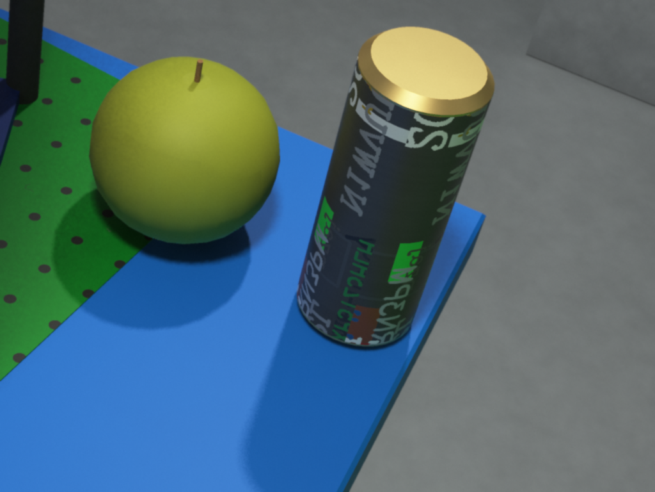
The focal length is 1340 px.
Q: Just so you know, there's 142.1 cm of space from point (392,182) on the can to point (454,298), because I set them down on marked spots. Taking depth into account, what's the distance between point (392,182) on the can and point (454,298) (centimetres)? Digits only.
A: 142.1
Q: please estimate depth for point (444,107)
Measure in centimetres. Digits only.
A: 48.5
